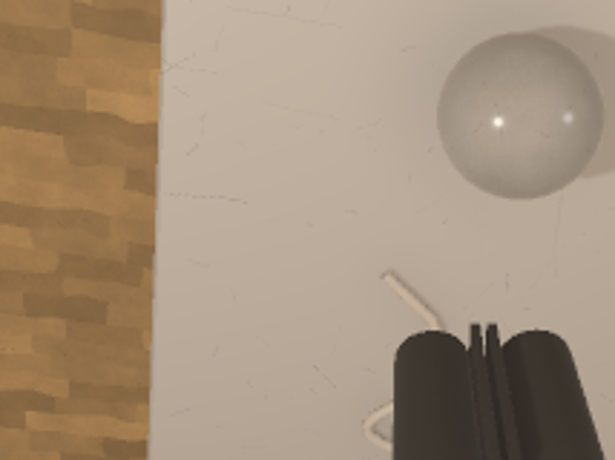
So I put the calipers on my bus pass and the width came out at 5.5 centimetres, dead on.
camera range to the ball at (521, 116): 21.8 centimetres
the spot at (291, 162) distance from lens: 29.4 centimetres
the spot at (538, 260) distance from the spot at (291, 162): 10.9 centimetres
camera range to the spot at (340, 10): 26.3 centimetres
